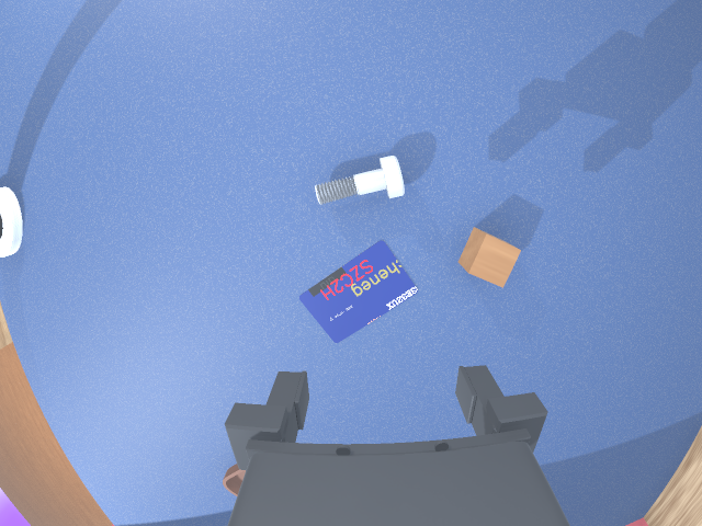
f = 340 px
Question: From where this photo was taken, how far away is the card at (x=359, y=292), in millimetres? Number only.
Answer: 282

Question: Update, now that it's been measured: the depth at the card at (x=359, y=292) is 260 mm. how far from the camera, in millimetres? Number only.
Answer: 260

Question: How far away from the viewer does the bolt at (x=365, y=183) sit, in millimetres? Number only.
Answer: 219

